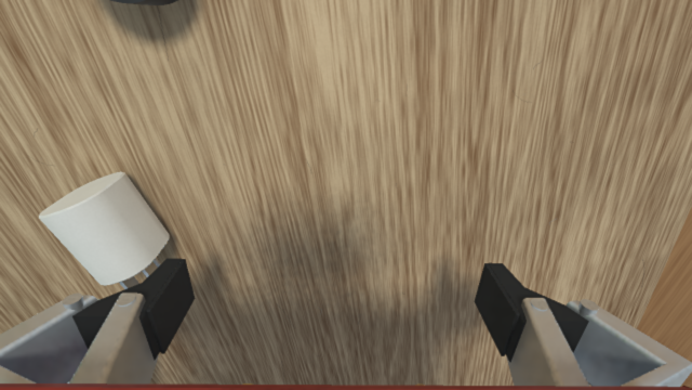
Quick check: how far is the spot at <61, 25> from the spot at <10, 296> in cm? 14.9
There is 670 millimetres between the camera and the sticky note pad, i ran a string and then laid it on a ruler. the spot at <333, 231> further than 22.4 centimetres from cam Nope.
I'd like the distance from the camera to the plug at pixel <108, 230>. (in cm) 12.2
